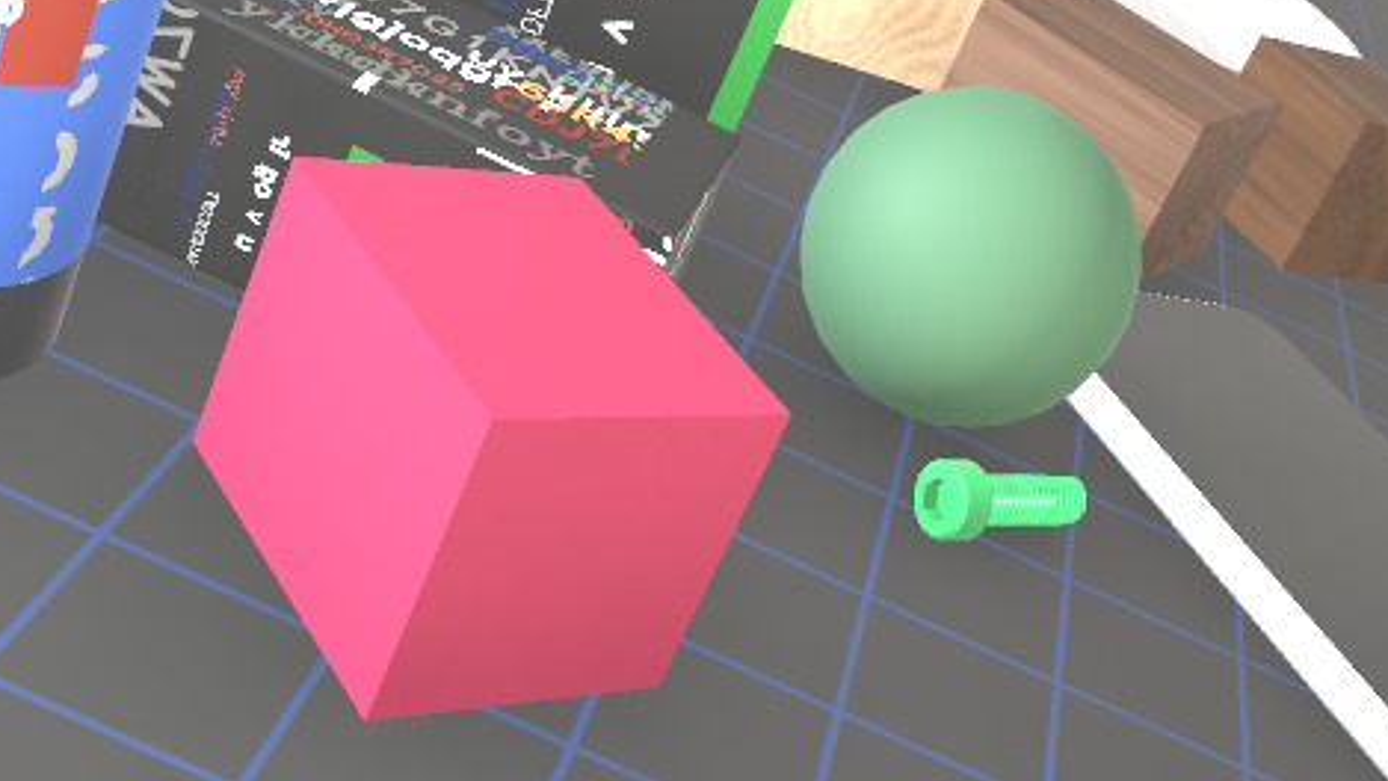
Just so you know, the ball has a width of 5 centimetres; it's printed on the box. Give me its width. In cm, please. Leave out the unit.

5

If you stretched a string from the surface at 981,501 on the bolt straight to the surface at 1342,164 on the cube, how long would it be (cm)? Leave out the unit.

19

